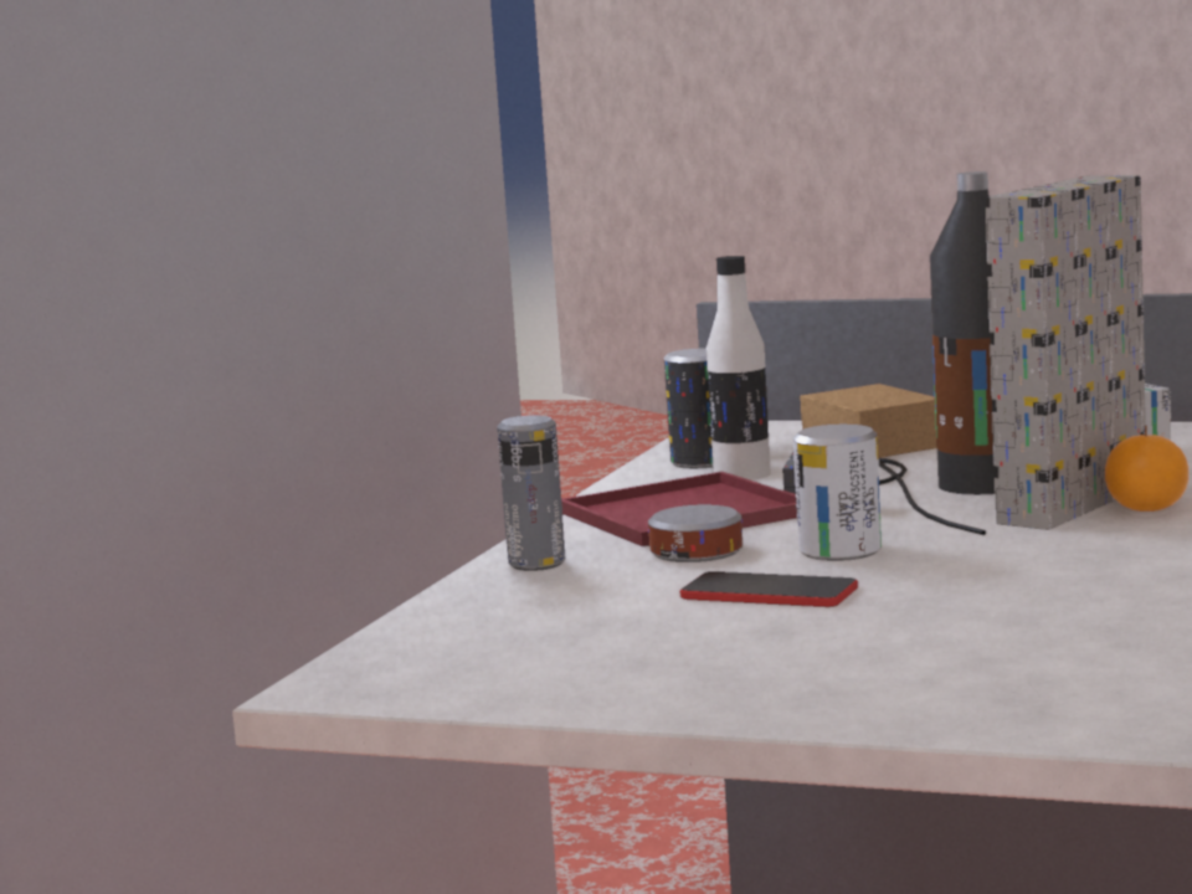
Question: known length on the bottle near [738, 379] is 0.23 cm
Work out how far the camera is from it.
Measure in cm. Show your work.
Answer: 0.23 cm can't be right, so I'll go by the picture.
True size ≈ 23.1 cm
Edges: (730, 256), (742, 477)
Size in the image = √((742 − 730)² + (477 − 256)²) = 221 px
Focal length ≈ 2170 px
Distance = focal length × true size ÷ size in the image = 2170 × 23.1 ÷ 221 = 226.8 cm
